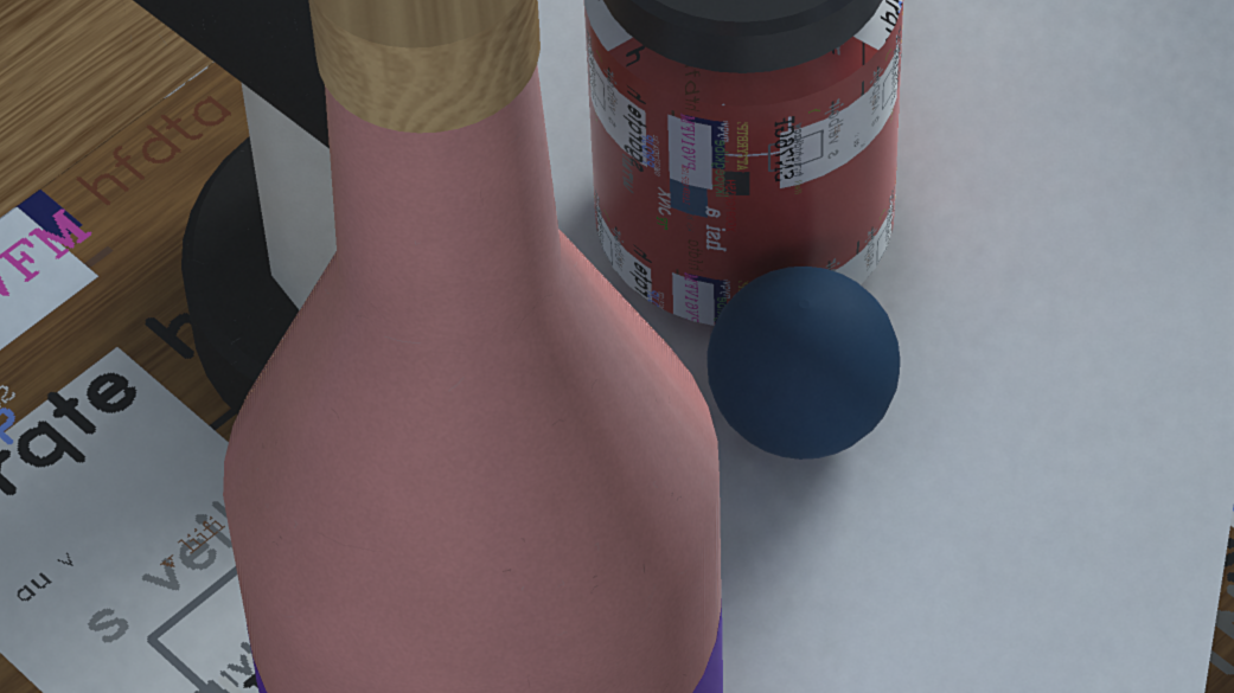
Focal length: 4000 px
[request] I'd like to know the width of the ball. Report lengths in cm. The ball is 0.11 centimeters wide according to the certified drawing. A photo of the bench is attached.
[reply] About 3.9 centimeters, going by the photo. Is 0.11 centimeters a typo?
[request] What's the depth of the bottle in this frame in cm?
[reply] Around 56.1 centimeters.
